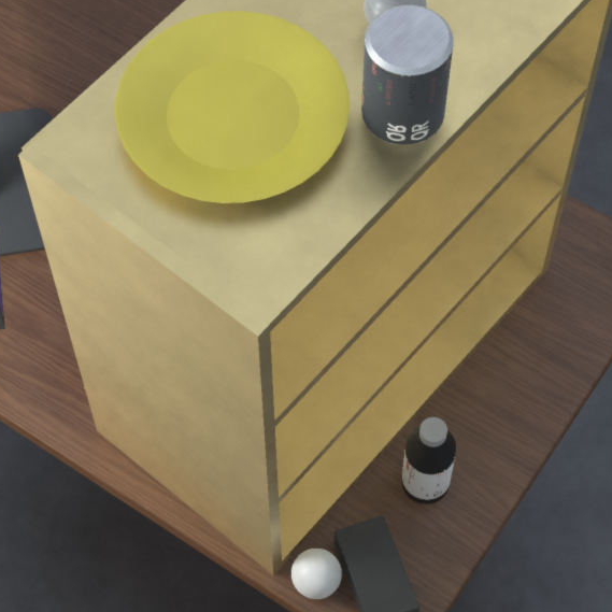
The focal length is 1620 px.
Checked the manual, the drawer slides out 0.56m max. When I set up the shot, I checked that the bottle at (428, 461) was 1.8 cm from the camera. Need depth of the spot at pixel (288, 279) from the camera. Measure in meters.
1.36m.
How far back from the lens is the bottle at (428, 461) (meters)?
1.8 cm can't be right. It looks like about 1.8m.
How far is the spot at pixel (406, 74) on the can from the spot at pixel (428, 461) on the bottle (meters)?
0.6m.
